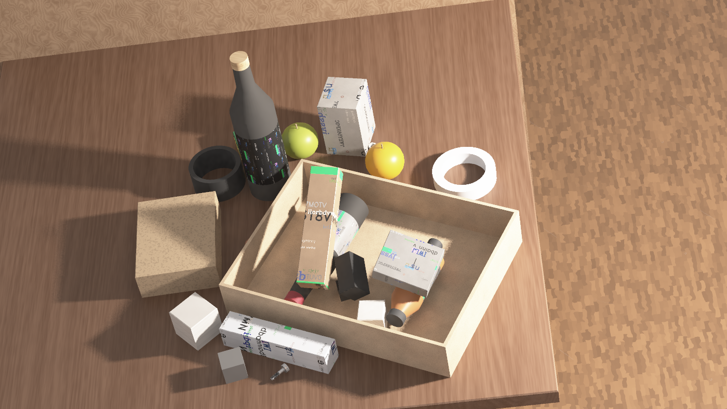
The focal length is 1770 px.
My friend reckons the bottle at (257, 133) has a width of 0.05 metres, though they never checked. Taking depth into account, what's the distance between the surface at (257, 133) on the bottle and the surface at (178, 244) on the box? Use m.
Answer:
~0.23 metres
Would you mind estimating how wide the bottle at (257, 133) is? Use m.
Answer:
~0.07 metres
